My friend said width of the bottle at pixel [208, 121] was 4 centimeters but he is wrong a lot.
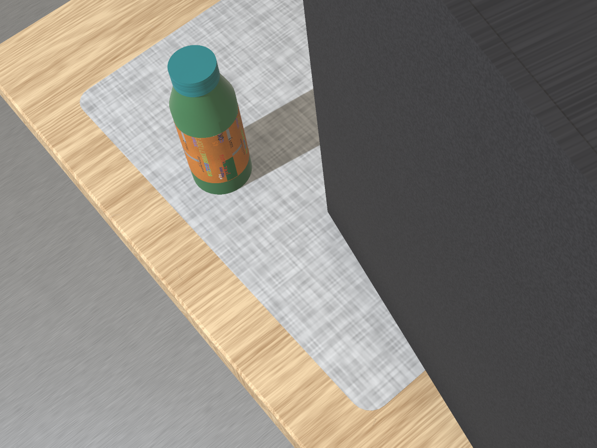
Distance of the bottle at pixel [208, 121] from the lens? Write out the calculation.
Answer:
Physical span ≈ 4.2 cm
Opposite edges: (176, 129), (239, 109)
Apparent span = √((239 − 176)² + (129 − 109)²) = 66 px
Focal length ≈ 920 px
Depth = focal length × physical span / apparent span = 920 × 4.2 / 66 = 58.5 cm
